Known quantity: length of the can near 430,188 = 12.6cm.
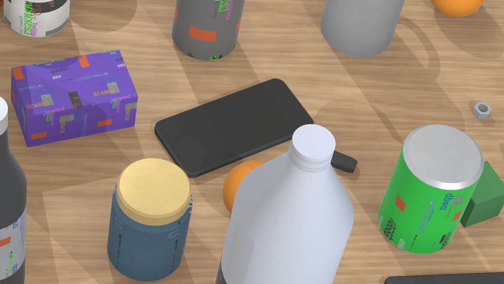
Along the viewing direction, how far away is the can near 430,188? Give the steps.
Actual span = 12.6 cm (given)
Opposite edges: (402, 249), (455, 128)
Apparent span = √((455 - 402)² + (249 - 128)²) = 132 px
Focal length ≈ 1330 px
Distance from the camera = focal length × actual span / apparent span = 1330 × 12.6 / 132 = 127.0 cm
